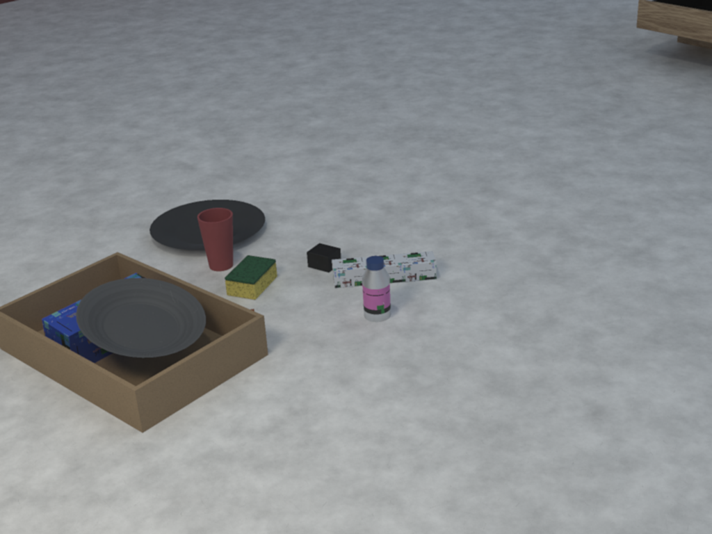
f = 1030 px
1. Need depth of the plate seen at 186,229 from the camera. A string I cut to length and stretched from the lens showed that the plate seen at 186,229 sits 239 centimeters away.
239 centimeters
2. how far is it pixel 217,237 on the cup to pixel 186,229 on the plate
25 centimeters
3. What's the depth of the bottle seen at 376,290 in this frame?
196 centimeters
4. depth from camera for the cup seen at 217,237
216 centimeters
